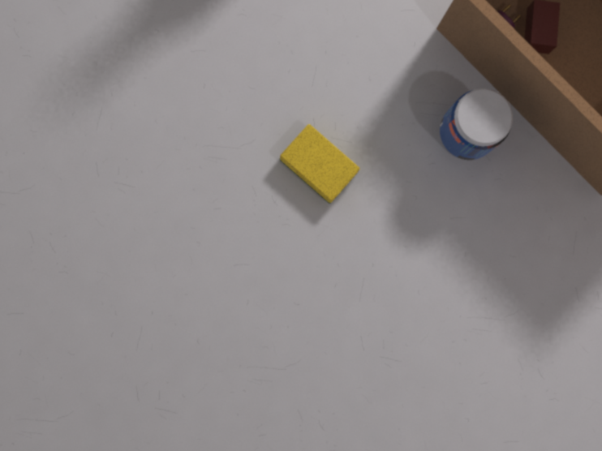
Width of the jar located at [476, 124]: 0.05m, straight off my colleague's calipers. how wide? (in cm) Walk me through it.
True span ≈ 5.0 cm (from the question)
Answer: 5.0 cm
